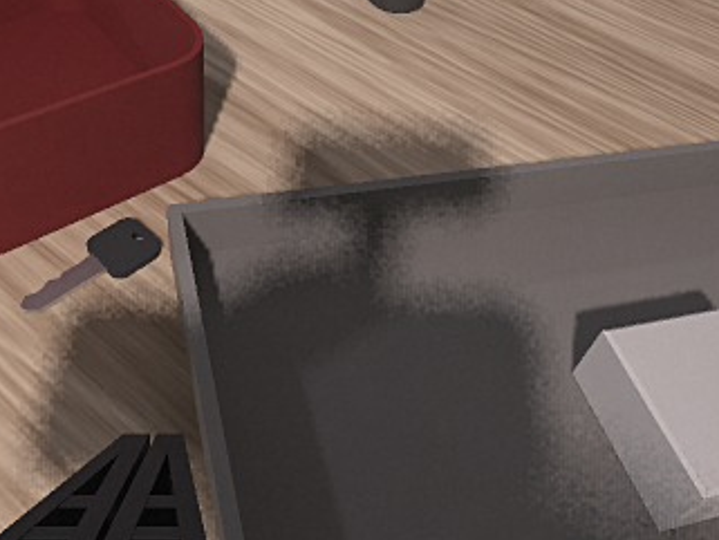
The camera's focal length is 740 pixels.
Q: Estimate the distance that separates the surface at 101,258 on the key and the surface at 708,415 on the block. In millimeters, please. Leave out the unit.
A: 192
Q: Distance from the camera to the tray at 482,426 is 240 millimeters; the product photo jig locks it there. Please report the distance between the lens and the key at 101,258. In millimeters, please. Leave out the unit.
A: 256
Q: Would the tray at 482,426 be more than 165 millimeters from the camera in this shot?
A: Yes
